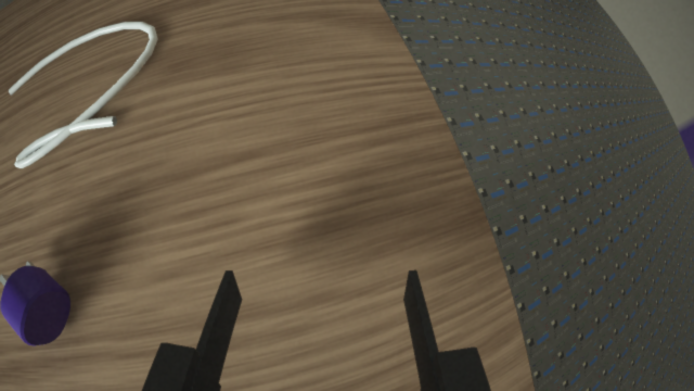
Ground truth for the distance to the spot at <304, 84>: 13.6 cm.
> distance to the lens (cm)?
13.6 cm
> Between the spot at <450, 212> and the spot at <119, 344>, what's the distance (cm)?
about 15.3 cm
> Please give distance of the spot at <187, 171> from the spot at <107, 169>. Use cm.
about 4.2 cm
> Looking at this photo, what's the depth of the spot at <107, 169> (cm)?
about 10.6 cm
